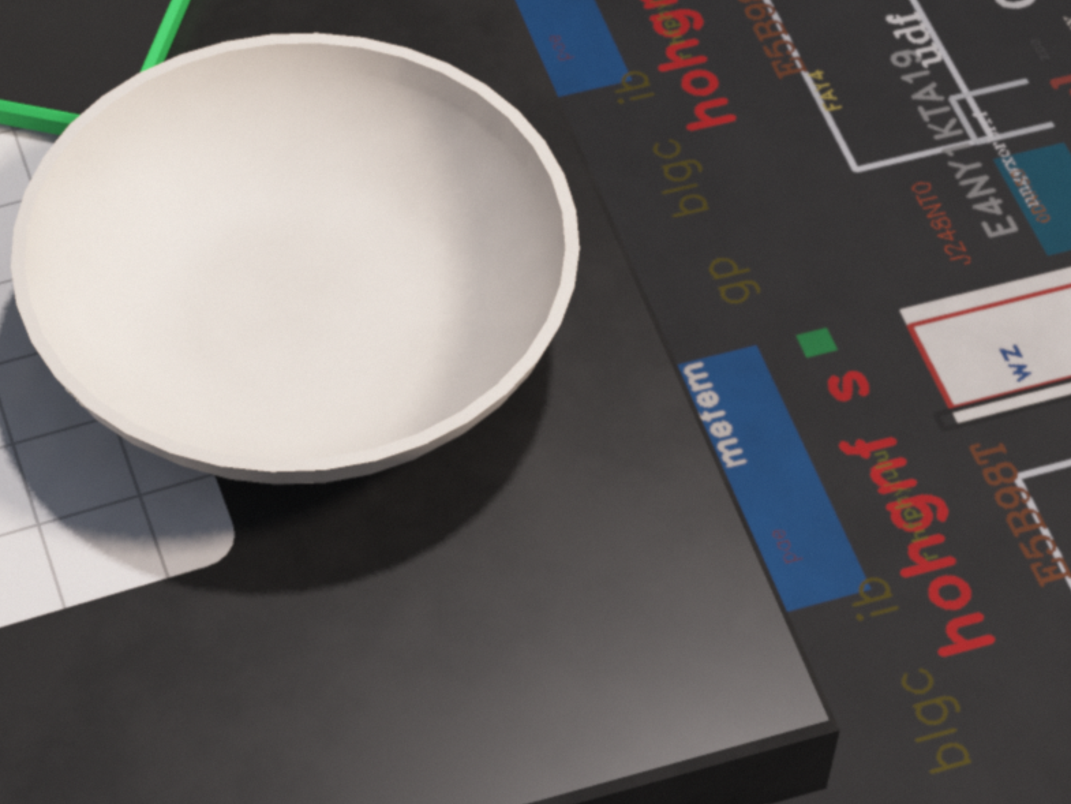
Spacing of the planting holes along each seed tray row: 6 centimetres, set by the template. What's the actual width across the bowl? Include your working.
Distance ≈ 59.9 cm
Endpoints: (12, 259), (576, 259)
Apparent size = 576 - 12 = 564 px
Focal length ≈ 2690 px
True size = distance × apparent size / focal length = 59.9 × 564 / 2690 = 12.6 cm
